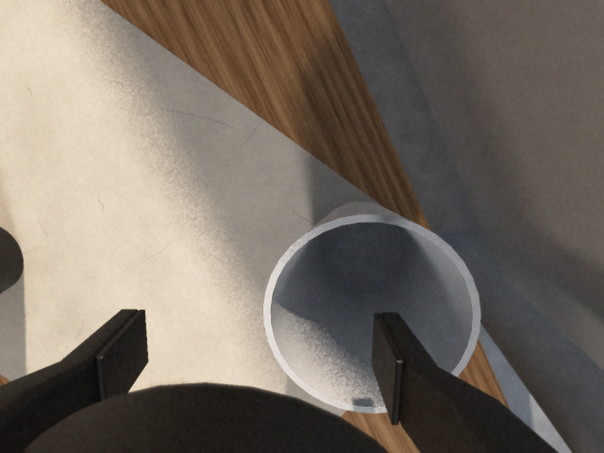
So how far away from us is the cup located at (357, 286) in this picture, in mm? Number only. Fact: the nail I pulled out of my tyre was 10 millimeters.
274
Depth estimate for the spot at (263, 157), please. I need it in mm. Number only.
266
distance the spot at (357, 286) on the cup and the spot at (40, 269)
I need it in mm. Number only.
236
